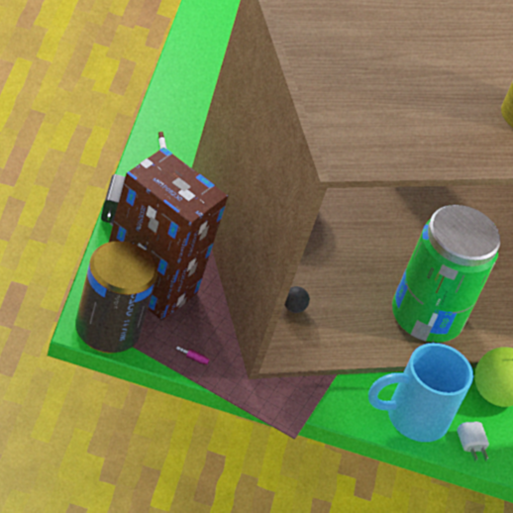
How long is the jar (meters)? 0.16 metres
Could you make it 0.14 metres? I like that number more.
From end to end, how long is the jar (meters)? 0.16 metres
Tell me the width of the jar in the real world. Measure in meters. 0.09 metres
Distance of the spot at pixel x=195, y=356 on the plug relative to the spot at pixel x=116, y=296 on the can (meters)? 0.14 metres
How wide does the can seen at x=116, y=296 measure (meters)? 0.07 metres
